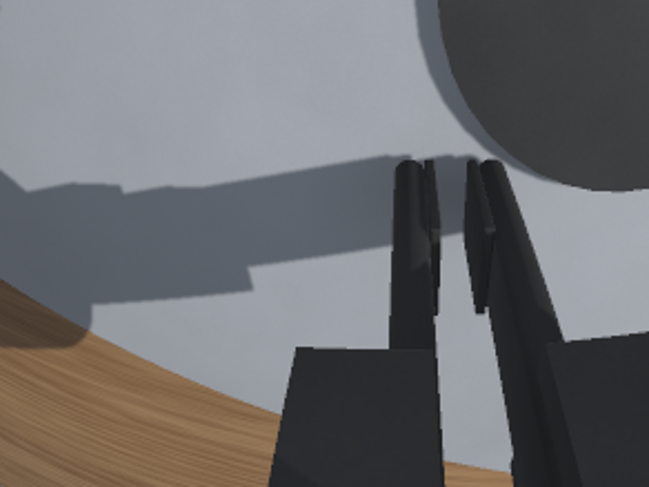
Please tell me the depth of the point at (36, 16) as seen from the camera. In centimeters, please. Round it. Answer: The depth at the point at (36, 16) is 11 cm.
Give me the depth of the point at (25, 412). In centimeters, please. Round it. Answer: The distance from the camera to the point at (25, 412) is 24 cm.
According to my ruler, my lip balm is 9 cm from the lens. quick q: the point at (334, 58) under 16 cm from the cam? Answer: yep
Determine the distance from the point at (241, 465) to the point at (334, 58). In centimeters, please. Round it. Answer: Taking depth into account, the point at (241, 465) and the point at (334, 58) are 19 cm apart.
